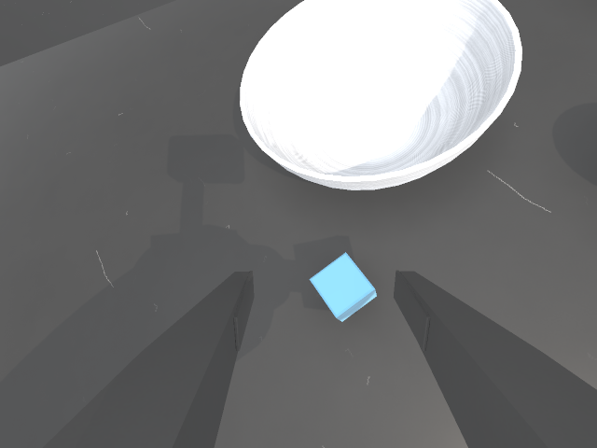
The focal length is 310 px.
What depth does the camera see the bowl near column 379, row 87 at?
Relative to the camera, the bowl near column 379, row 87 sits at a depth of 246 mm.
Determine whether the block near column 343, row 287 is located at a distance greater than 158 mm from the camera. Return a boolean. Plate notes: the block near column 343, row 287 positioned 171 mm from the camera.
true
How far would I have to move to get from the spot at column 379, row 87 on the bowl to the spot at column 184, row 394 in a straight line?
Taking depth into account, the spot at column 379, row 87 on the bowl and the spot at column 184, row 394 are 243 mm apart.
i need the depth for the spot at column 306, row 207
In camera coordinates, the spot at column 306, row 207 has a depth of 225 mm.
